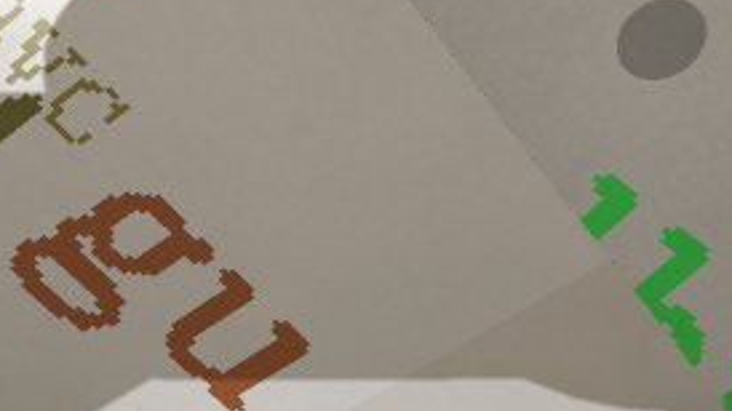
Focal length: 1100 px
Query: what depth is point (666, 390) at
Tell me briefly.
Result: Maybe 111 millimeters.
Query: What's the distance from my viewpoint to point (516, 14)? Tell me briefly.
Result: I'd say 88 millimeters.
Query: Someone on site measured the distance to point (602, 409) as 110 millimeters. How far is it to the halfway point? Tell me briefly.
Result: It works out to 55 millimeters.
